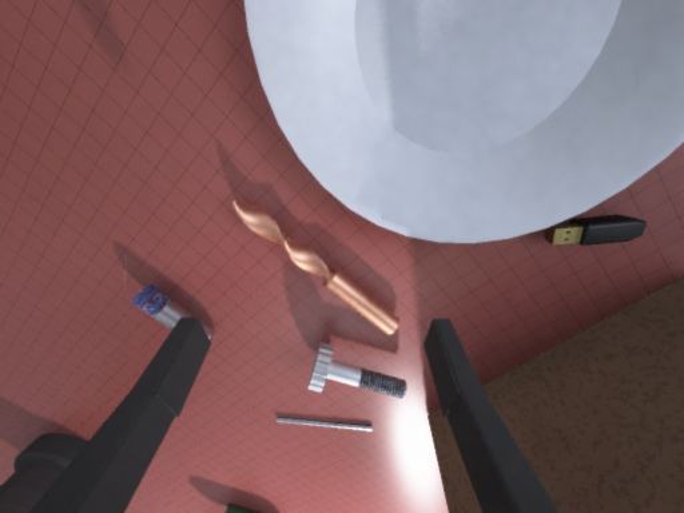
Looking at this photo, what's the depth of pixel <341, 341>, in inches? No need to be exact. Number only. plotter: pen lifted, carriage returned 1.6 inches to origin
7
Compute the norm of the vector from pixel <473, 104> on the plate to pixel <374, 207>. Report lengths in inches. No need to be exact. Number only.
2
